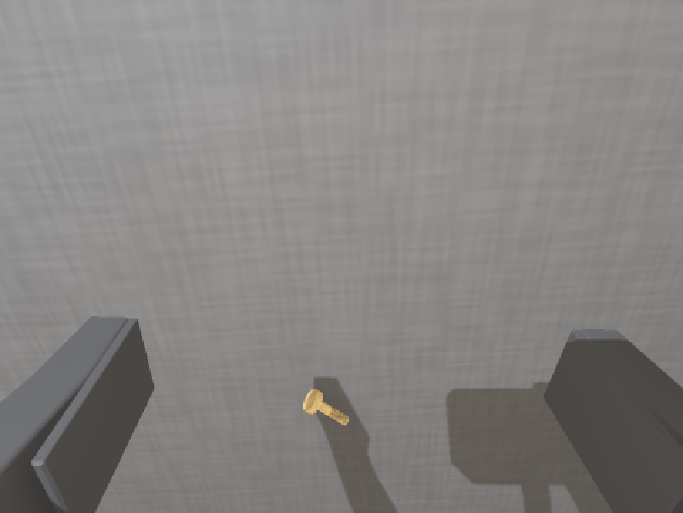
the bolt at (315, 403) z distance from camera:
239 mm
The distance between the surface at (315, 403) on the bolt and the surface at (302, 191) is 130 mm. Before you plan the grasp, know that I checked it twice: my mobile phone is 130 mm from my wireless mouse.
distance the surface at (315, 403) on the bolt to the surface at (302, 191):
130 mm
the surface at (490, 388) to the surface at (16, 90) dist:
295 mm
